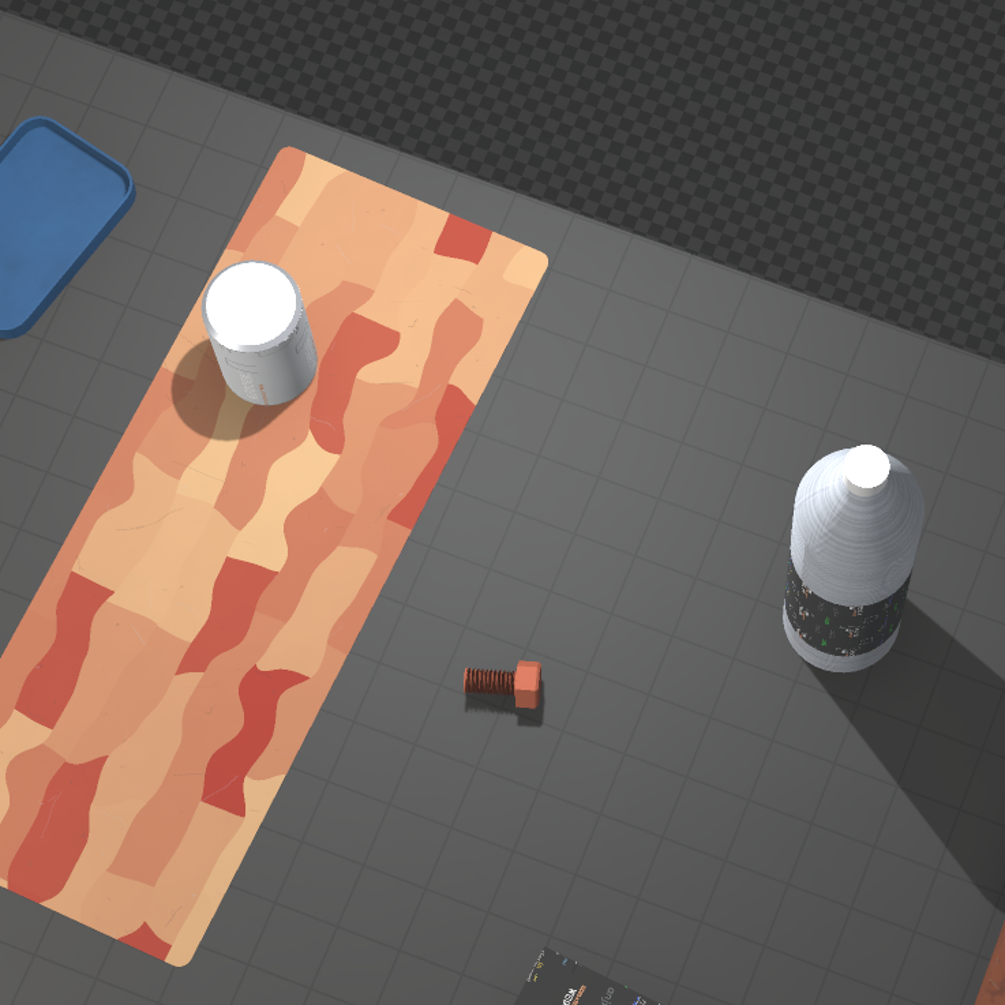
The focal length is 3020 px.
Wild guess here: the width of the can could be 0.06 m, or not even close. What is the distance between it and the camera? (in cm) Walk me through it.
Actual size ≈ 7.2 cm
Edge pixels: (213, 346), (307, 319)
Size in the image = √((307 − 213)² + (346 − 319)²) = 98 px
Distance = focal length × actual size ÷ size in the image = 3020 × 7.2 ÷ 98 = 221.9 cm
